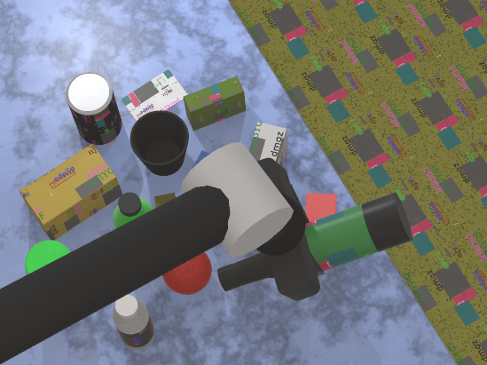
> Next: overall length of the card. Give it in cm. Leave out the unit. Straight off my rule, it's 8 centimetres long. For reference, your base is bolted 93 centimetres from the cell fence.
8
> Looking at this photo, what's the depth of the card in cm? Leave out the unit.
212
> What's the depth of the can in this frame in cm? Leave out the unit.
199
